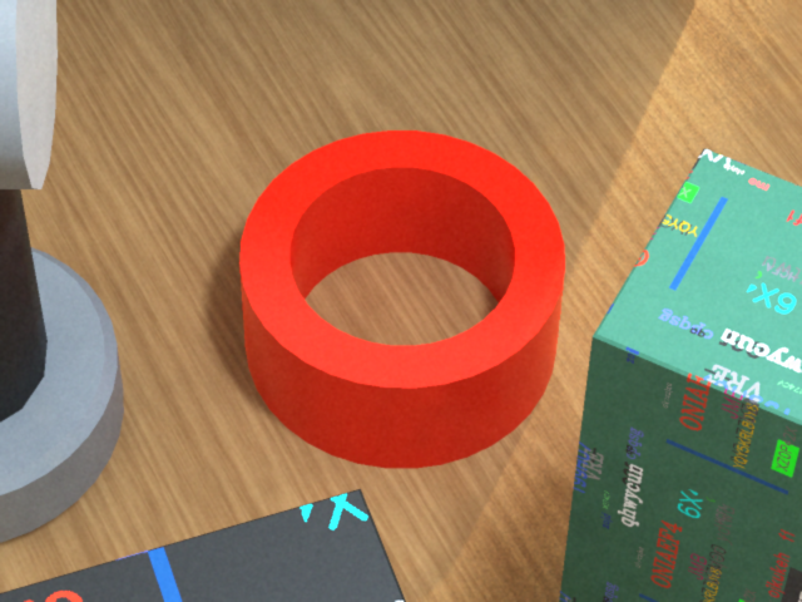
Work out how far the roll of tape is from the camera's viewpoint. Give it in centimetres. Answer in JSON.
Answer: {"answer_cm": 87.5}
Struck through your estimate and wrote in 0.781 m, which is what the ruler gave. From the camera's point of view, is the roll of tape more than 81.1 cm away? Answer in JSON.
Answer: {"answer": false}
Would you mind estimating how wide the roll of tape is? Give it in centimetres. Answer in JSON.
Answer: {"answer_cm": 9.5}
